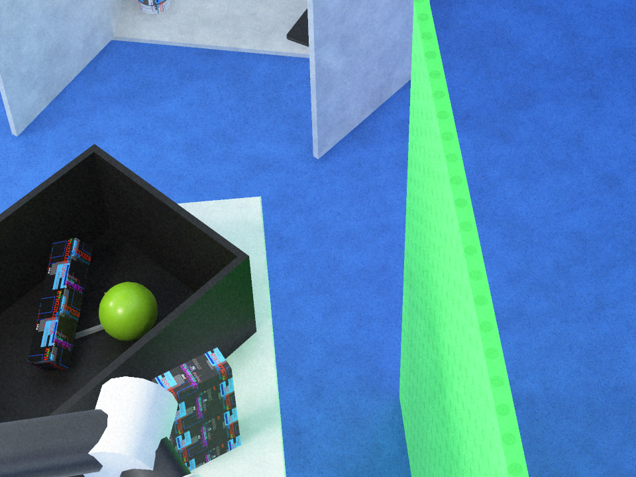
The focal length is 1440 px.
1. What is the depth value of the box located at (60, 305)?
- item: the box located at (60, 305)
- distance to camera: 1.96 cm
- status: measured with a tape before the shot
It looks closer to 1.96 meters, so I'd double-check that 1.96 cm.
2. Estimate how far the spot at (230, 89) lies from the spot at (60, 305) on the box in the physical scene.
roughly 1.28 meters
